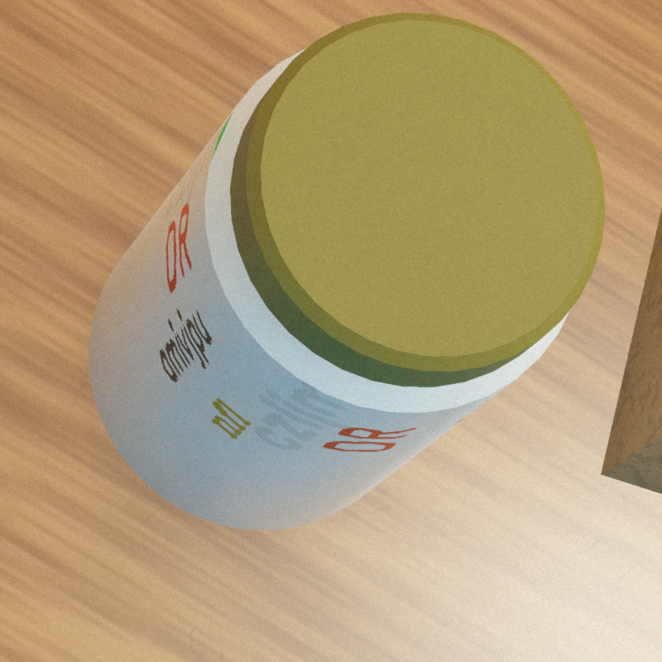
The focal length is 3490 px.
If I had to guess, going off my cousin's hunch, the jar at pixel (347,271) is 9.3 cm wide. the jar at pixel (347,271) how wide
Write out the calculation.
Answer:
Distance from the camera ≈ 58.9 cm
Edges: (195, 159), (497, 393)
Size in pixels = √((497 − 195)² + (393 − 159)²) = 382 px
True size = distance from the camera × size in pixels / focal length = 58.9 × 382 / 3490 = 6.4 cm
